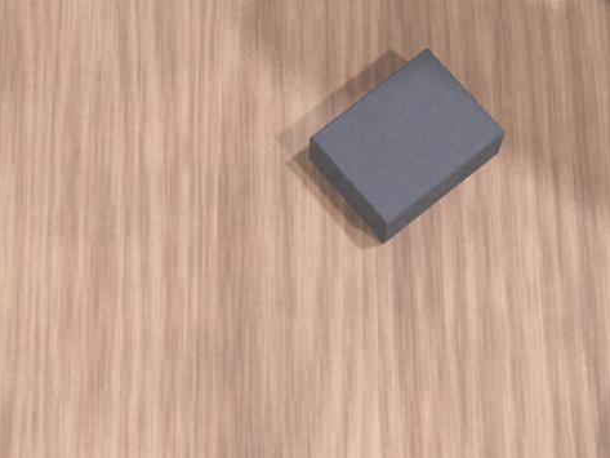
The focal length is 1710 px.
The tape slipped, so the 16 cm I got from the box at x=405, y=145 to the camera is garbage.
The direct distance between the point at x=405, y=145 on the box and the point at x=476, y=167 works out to 3.6 cm.
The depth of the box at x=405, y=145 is 69.2 cm.
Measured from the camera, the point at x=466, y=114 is 69.7 cm away.
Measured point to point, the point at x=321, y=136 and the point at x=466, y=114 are 6 cm apart.
